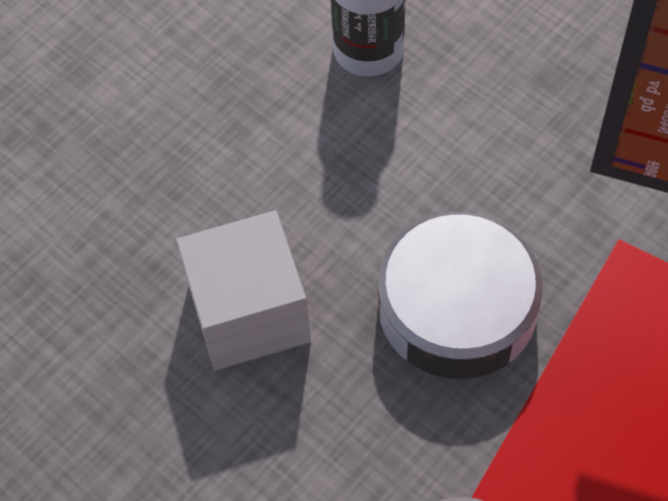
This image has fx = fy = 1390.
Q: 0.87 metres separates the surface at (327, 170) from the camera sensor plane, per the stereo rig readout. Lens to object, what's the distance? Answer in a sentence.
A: The z-distance from the camera to the surface at (327, 170) is 0.87 metres.
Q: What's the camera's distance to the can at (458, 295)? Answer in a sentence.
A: The range from the camera to the can at (458, 295) is 0.784 metres.
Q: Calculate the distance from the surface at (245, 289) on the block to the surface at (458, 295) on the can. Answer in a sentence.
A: Measured in 3D, the distance from the surface at (245, 289) on the block to the surface at (458, 295) on the can is 0.12 metres.
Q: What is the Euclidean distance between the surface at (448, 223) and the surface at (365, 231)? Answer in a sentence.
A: Going straight from the surface at (448, 223) to the surface at (365, 231) covers 0.064 metres.
